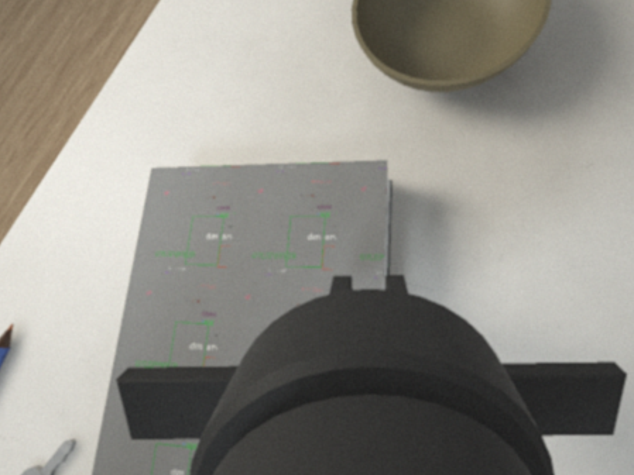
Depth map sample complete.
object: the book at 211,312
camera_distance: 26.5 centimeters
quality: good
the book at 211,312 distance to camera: 26.5 centimeters
